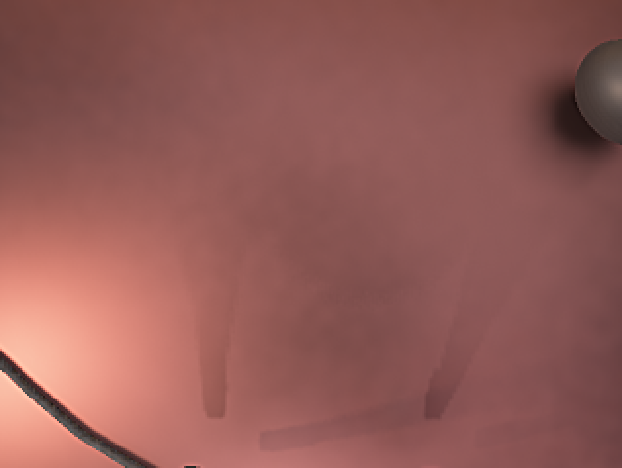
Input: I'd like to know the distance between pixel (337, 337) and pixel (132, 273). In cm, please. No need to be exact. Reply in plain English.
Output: Roughly 9 centimetres.
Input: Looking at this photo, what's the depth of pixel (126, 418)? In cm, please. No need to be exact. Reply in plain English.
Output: Around 17 centimetres.
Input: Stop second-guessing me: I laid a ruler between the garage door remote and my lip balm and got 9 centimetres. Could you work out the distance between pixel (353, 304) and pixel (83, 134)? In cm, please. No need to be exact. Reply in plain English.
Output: Around 13 centimetres.
